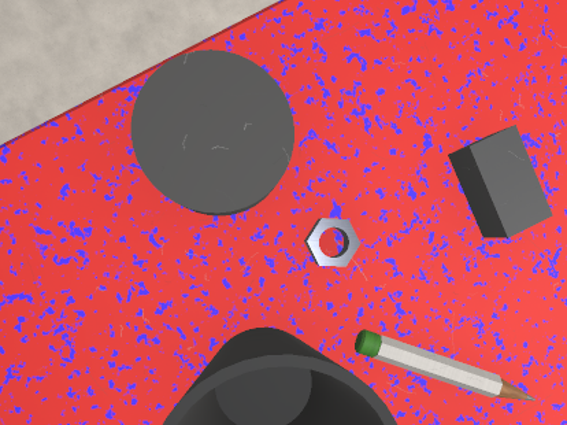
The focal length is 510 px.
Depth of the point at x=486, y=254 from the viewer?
0.222 m
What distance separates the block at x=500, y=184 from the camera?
0.202 m
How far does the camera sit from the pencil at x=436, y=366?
0.208 m
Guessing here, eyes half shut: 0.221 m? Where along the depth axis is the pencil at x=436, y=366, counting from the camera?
0.208 m
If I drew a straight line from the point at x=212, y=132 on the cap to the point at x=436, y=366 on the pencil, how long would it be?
0.131 m
